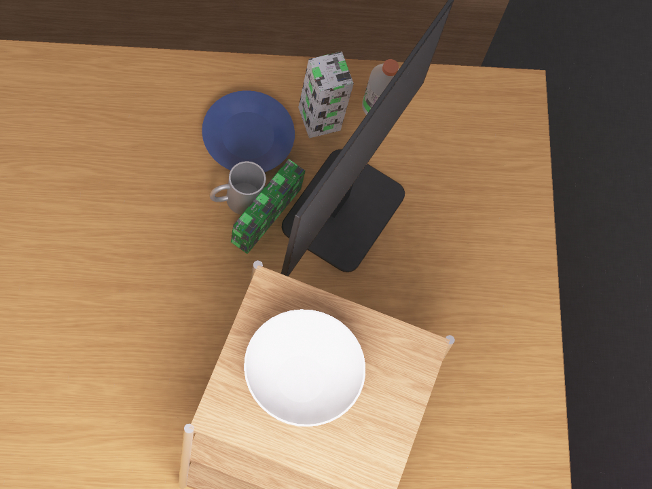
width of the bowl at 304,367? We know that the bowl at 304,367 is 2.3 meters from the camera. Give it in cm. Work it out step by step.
Distance ≈ 230.0 cm, as given
Edges: (244, 368), (365, 368)
Size in the image = 365 - 244 = 121 px
Focal length ≈ 1500 px
Physical size = distance × size in the image / focal length = 230.0 × 121 / 1500 = 18.6 cm
